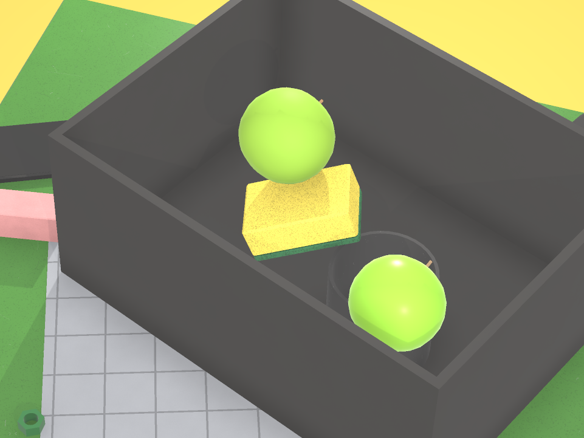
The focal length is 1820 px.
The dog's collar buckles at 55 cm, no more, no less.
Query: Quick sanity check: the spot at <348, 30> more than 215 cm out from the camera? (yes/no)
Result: no
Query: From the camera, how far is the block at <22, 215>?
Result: about 162 cm
